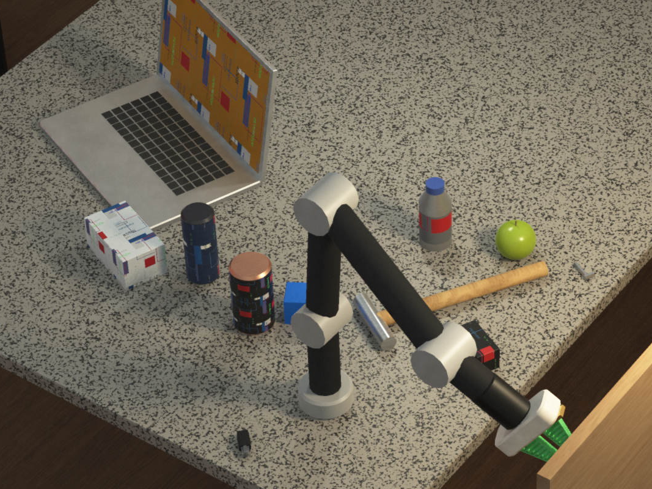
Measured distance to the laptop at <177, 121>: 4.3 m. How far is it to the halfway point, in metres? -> 2.15 m.
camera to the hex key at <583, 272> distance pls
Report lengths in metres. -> Roughly 3.98 m.
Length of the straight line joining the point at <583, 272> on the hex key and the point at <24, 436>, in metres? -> Roughly 1.2 m.
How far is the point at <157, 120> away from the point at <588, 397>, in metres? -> Roughly 0.98 m.
